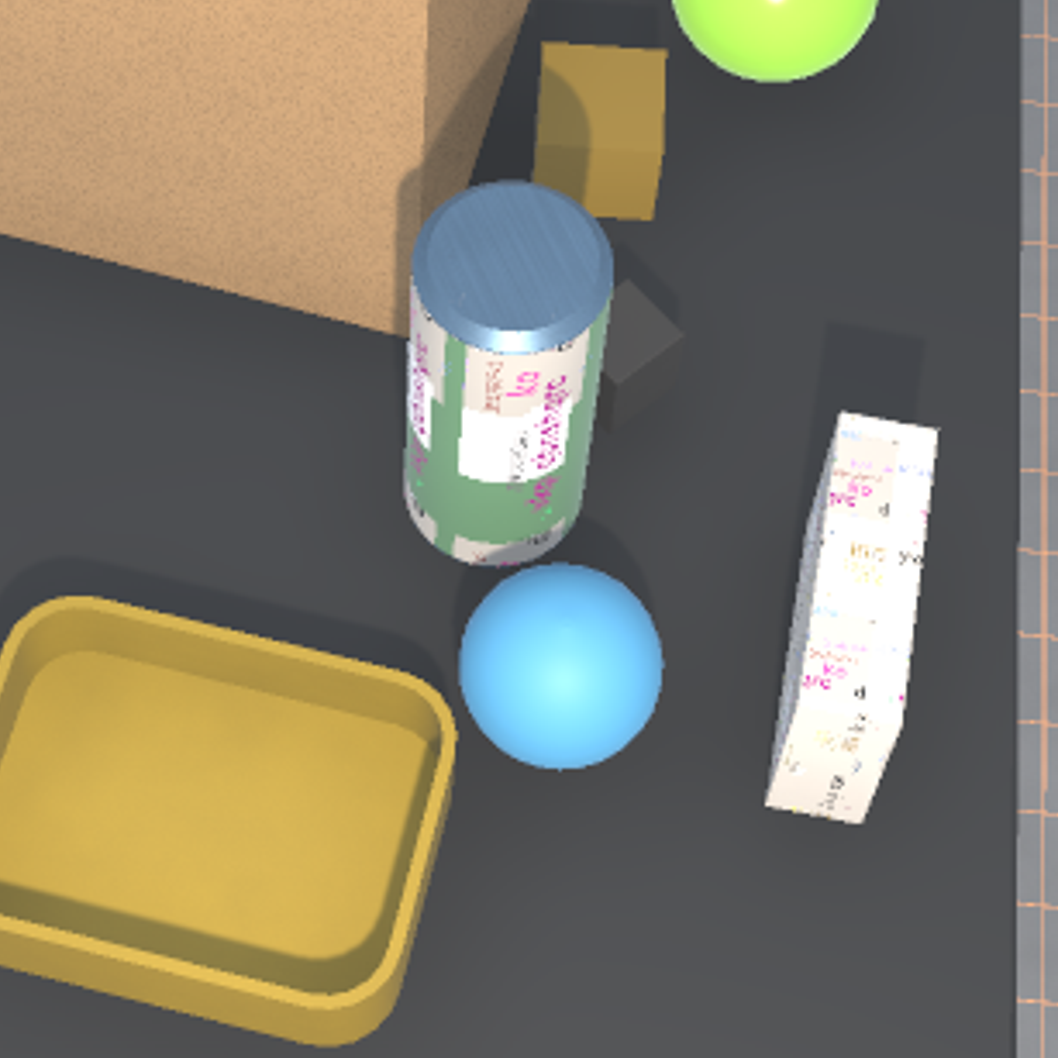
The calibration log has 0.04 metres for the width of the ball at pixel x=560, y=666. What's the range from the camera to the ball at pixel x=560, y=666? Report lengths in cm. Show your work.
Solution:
Actual span ≈ 4.0 cm, as given
Edge pixels: (460, 666), (659, 666)
Span in pixels = 659 - 460 = 199 px
Focal length ≈ 2910 px
Depth = focal length × actual span / span in pixels = 2910 × 4.0 / 199 = 58.5 cm
